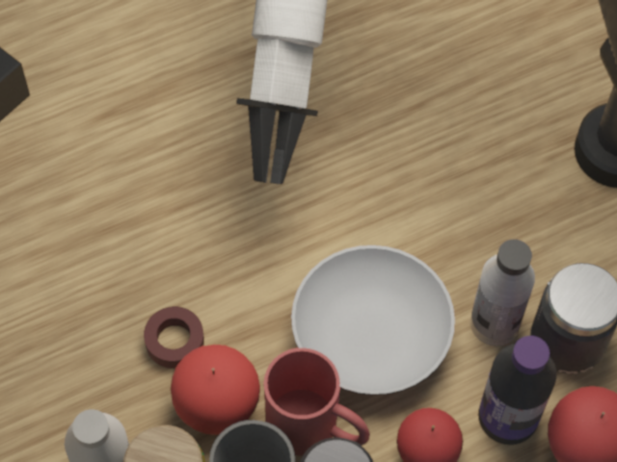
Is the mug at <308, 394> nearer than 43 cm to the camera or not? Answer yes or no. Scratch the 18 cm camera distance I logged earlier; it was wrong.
no
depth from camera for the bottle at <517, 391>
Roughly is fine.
129 cm
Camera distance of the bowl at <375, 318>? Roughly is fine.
145 cm
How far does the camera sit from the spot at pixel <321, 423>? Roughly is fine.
132 cm
